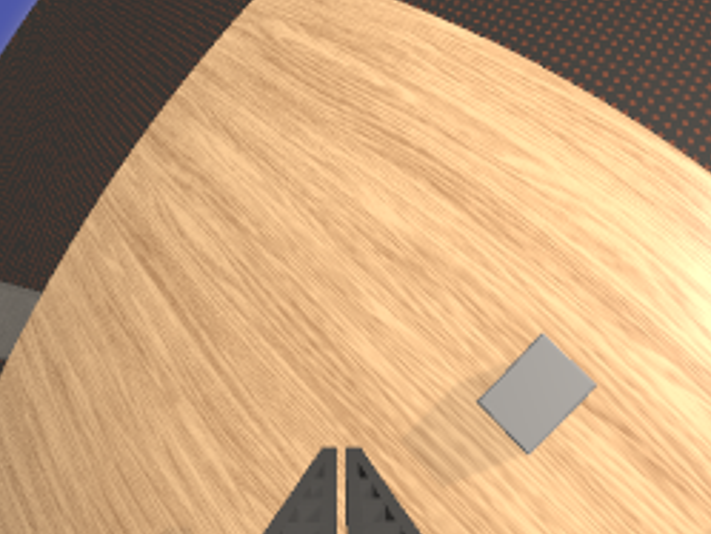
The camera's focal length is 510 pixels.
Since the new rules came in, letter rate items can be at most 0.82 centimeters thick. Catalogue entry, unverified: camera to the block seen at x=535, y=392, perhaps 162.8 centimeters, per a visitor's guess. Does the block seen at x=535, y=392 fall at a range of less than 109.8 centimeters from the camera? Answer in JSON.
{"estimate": true}

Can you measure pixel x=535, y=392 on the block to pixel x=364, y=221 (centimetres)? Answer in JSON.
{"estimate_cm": 16.9}

